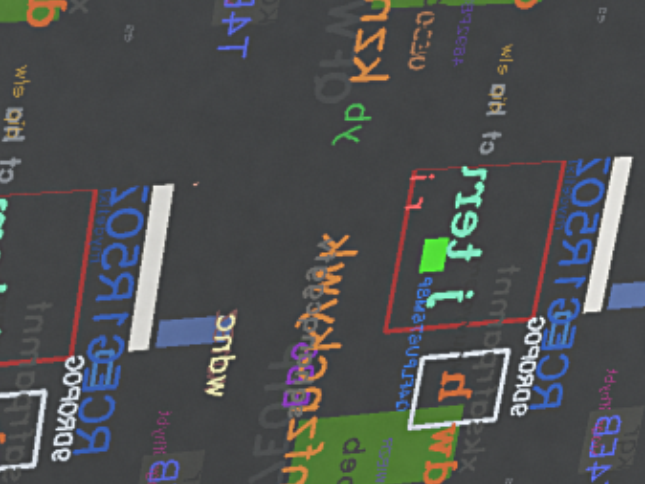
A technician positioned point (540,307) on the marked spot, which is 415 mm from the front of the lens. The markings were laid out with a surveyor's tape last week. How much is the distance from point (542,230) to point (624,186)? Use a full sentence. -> The direct distance between point (542,230) and point (624,186) works out to 11 mm.
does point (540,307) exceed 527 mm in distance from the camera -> No
